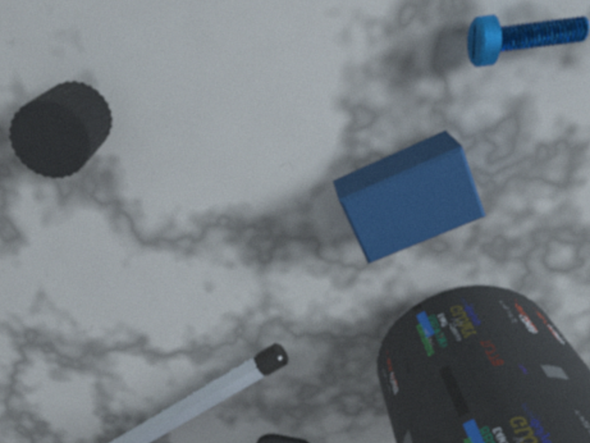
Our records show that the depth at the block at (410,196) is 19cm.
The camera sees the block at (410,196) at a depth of 19cm.
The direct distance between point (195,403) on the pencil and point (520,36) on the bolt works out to 19cm.
